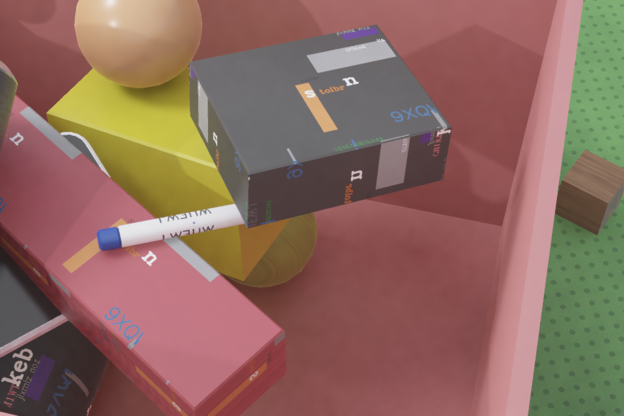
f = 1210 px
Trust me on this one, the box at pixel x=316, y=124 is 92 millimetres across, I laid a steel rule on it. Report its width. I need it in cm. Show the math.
Physical size ≈ 9.2 cm (as stated)
No estimate is needed, so the answer is 9.2 cm.
